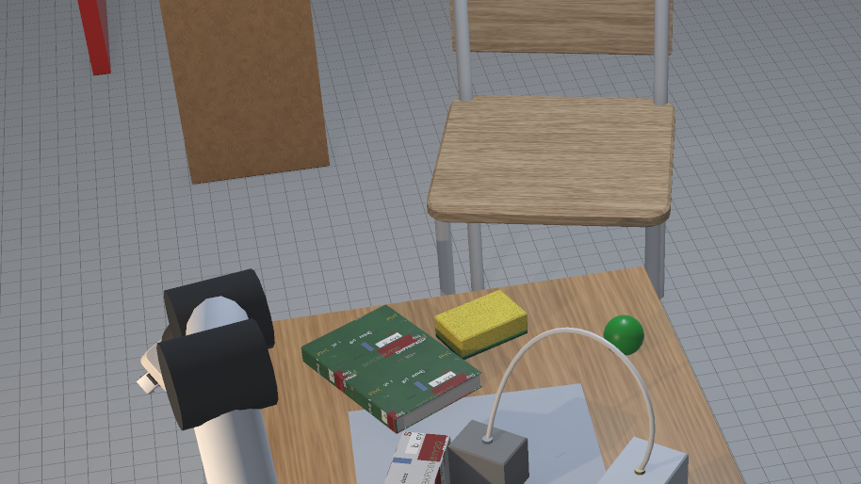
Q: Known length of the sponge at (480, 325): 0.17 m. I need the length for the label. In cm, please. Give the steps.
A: True size = 17.0 cm (from the question)
Answer: 17.0 cm
